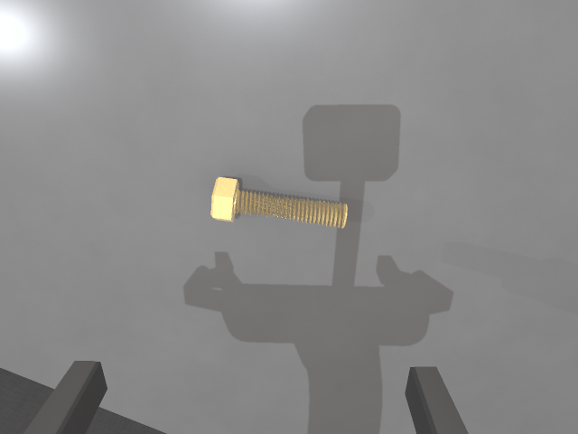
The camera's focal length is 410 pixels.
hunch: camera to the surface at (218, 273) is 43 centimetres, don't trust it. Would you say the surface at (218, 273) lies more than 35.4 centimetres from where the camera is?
no
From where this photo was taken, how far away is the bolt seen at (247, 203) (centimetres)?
24.8 centimetres
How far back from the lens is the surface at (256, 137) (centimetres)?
24.9 centimetres
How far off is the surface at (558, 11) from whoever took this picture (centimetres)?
21.6 centimetres
